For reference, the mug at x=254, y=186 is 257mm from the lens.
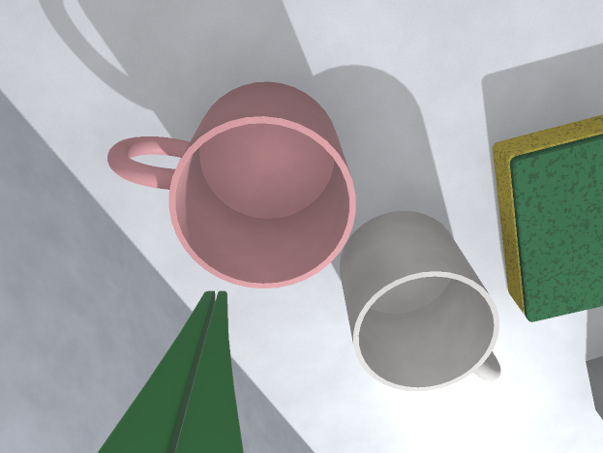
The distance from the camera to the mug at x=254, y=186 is 257mm.
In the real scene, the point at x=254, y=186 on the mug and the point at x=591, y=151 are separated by 151mm, point to point.
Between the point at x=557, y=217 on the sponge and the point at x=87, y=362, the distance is 447mm.
